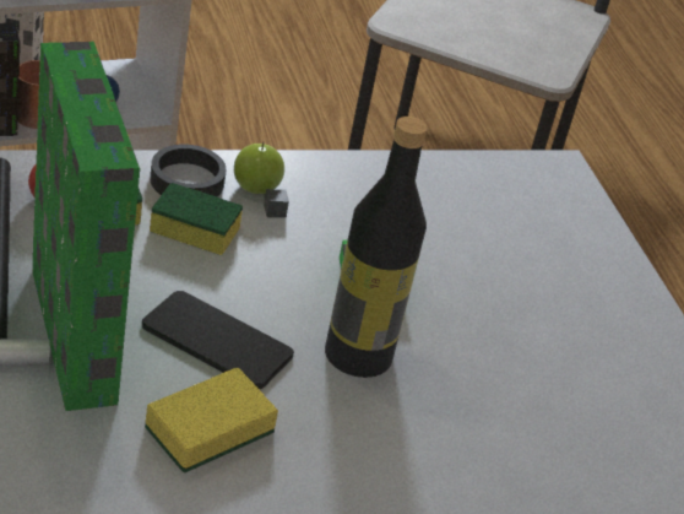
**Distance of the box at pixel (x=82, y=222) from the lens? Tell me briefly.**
Roughly 1.22 metres.

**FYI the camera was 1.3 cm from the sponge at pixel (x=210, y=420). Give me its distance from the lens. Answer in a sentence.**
That 1.3 cm doesn't fit this picture. I'd estimate 1.34 metres.

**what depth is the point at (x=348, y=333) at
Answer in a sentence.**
The depth is 1.44 metres.

